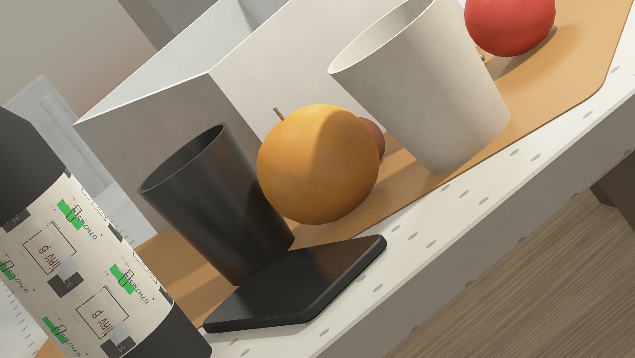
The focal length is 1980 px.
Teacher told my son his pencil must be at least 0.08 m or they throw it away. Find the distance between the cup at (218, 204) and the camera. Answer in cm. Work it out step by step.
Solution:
Physical size ≈ 6.4 cm
Edge pixels: (182, 236), (258, 181)
Size in pixels = √((258 − 182)² + (236 − 181)²) = 94 px
Depth = focal length × physical size ÷ size in pixels = 1980 × 6.4 ÷ 94 = 134.8 cm
